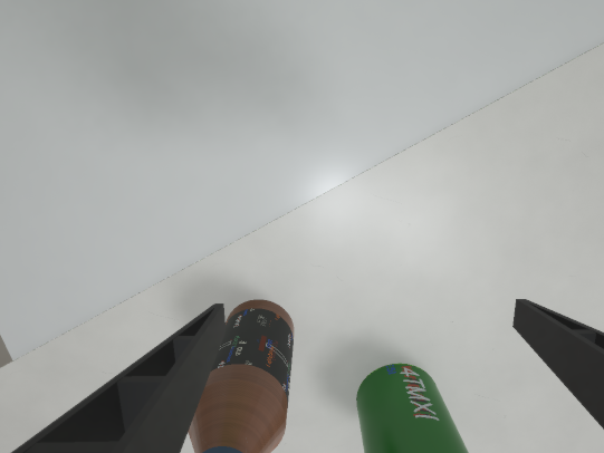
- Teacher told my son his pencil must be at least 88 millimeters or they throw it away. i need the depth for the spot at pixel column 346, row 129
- roughly 259 millimeters
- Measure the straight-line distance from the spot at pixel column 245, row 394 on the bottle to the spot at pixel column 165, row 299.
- roughly 134 millimeters
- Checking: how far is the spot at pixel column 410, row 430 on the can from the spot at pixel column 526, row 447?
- roughly 183 millimeters
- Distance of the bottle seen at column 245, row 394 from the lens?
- roughly 200 millimeters
